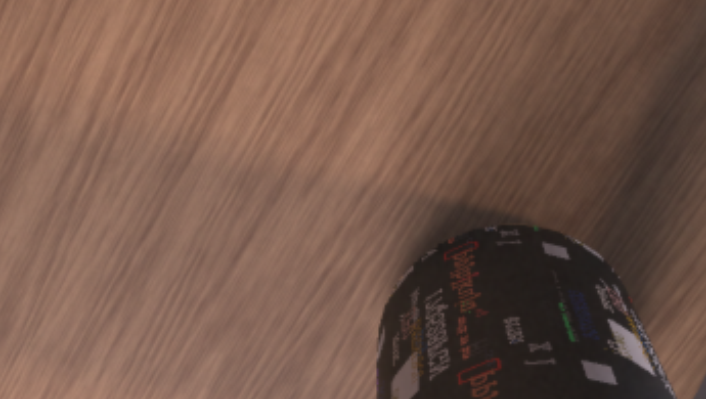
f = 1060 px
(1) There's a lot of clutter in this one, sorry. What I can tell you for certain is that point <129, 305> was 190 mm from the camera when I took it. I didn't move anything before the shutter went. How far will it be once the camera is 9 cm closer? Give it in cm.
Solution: 10 cm
